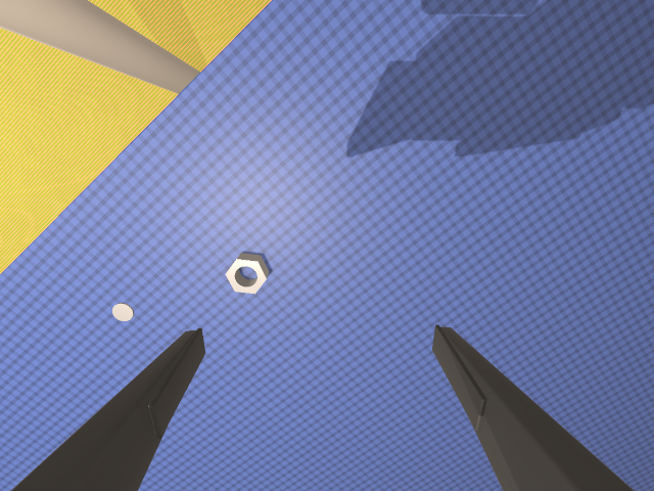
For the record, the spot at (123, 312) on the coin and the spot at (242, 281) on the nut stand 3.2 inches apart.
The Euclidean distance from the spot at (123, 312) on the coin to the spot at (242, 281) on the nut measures 3.2 inches.
